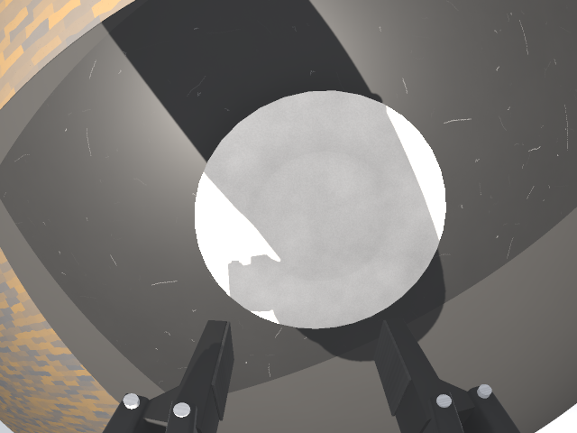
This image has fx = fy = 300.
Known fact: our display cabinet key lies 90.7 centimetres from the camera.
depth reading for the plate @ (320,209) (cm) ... 17.1
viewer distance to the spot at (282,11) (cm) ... 13.3
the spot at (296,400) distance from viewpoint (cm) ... 24.7
